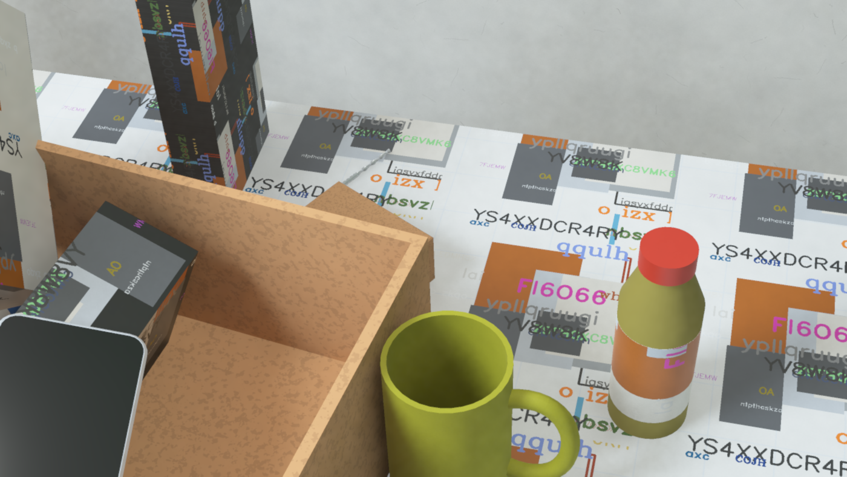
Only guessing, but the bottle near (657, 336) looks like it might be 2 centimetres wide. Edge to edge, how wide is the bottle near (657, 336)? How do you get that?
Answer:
Depth: about 70.5 cm
Edge pixels: (615, 326), (699, 339)
Span in the image = sqrt((699 - 615)^2 + (339 - 326)^2) = 85 px
Focal length: about 1330 px
True span = depth * span in the image / focal length = 70.5 * 85 / 1330 = 4.5 cm
